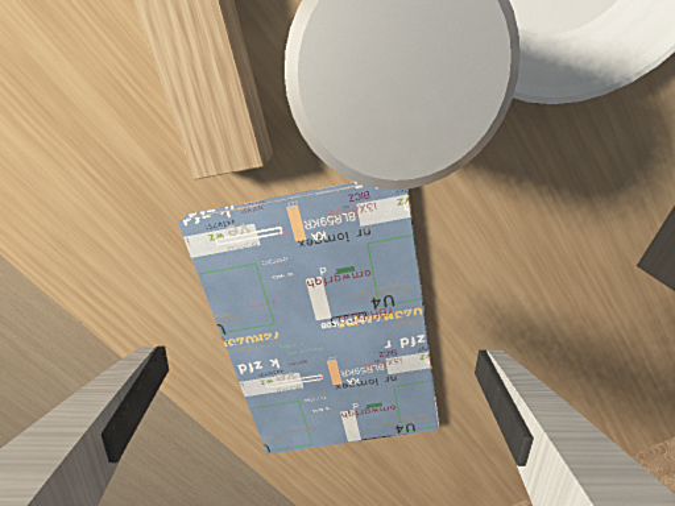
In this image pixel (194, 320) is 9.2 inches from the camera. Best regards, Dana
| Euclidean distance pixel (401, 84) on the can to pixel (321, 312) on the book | 5.9 inches. |
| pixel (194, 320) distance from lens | 9.2 inches. |
